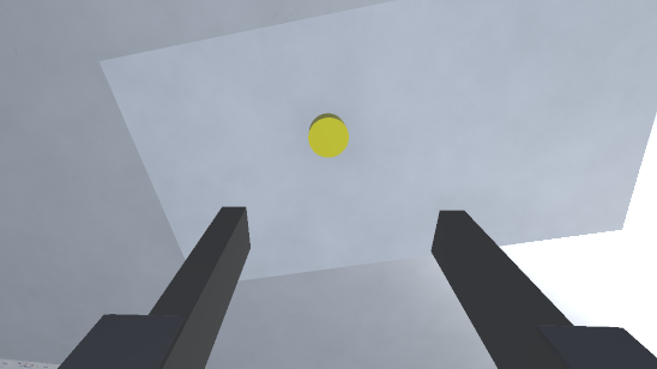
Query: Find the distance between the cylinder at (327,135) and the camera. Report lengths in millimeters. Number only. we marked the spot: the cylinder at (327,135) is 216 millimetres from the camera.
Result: 216
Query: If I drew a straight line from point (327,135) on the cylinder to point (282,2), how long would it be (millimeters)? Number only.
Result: 102
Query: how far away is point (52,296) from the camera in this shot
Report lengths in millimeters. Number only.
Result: 298
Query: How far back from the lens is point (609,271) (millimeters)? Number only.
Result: 309
